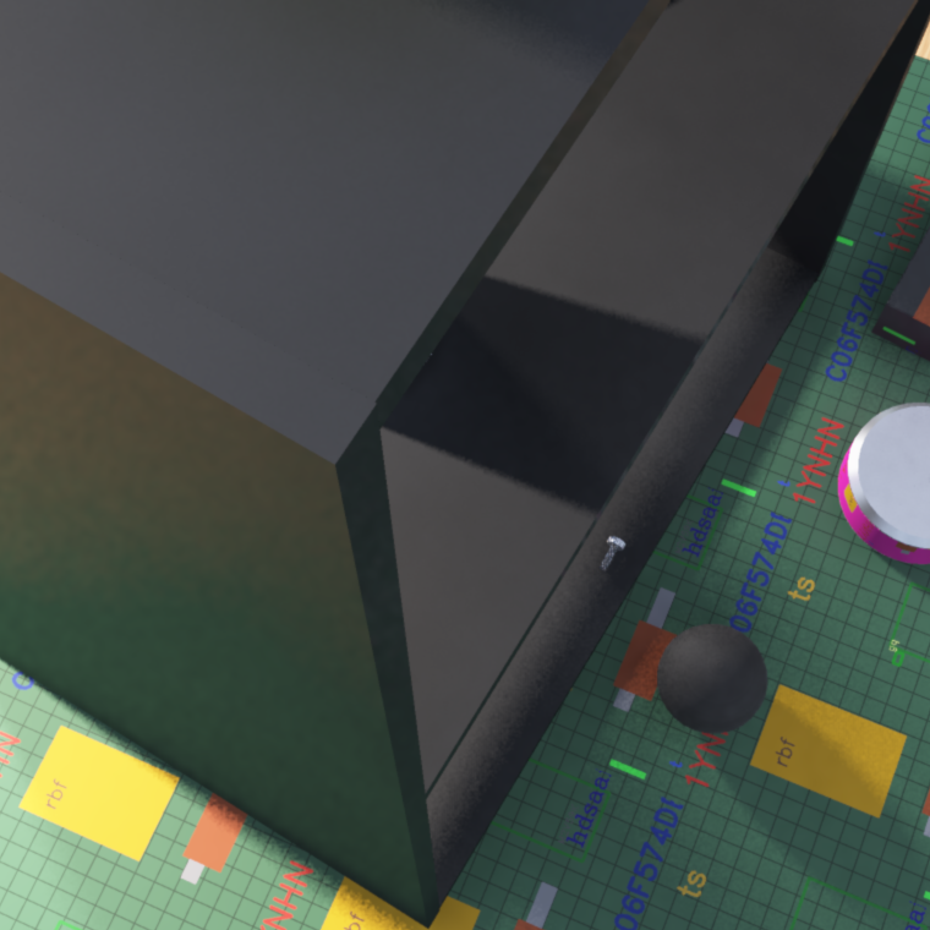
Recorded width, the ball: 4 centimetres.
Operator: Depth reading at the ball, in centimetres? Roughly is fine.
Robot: About 60 centimetres
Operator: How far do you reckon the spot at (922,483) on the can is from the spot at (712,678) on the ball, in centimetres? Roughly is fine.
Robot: About 12 centimetres
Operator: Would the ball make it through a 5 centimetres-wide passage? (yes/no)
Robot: Yes
